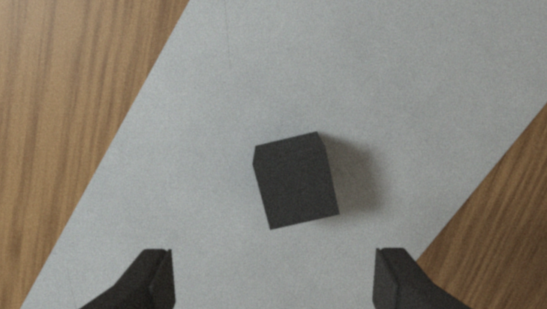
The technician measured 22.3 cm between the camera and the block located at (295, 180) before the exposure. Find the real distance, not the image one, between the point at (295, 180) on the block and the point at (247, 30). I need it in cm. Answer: 9.5 cm
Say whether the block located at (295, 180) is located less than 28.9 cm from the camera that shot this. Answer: yes
